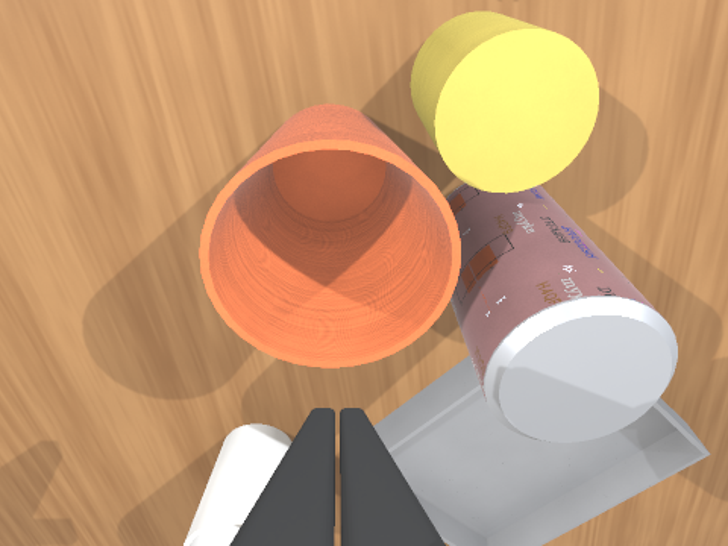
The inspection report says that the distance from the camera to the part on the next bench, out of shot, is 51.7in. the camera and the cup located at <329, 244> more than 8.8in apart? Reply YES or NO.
YES
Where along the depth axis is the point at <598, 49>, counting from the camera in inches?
Around 9.8in
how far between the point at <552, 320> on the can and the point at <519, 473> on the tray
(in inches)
Around 10.2in
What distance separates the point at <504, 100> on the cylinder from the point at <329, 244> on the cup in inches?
Around 4.2in
